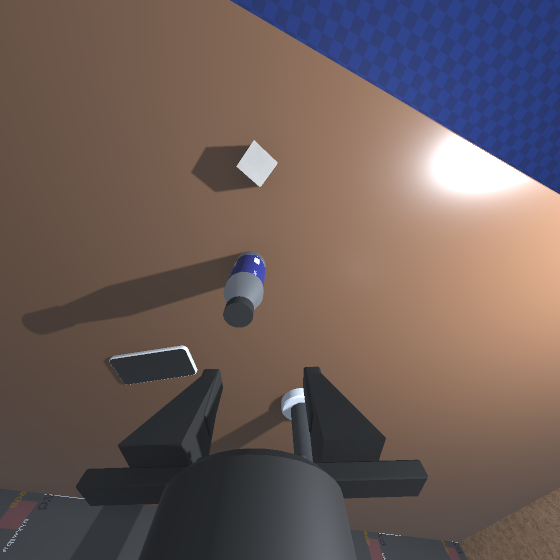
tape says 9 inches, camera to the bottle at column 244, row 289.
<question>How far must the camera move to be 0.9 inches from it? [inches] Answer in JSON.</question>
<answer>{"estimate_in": 8.1}</answer>
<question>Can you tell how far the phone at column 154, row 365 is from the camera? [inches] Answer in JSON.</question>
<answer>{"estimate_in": 16.3}</answer>
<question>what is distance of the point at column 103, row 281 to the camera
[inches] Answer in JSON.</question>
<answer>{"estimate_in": 13.6}</answer>
